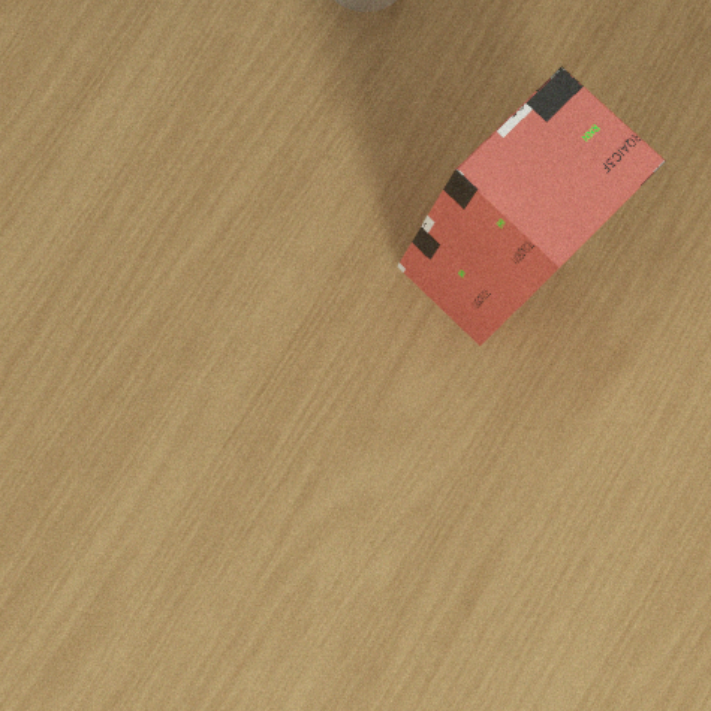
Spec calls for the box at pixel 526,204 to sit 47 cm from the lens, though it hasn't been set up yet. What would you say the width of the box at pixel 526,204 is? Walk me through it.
Depth ≈ 70.0 cm
Endpoints: (471, 153), (572, 254)
Apparent size = √((572 − 471)² + (254 − 153)²) = 143 px
Focal length ≈ 1550 px
Real size = depth × apparent size ÷ focal length = 70.0 × 143 ÷ 1550 = 6.5 cm
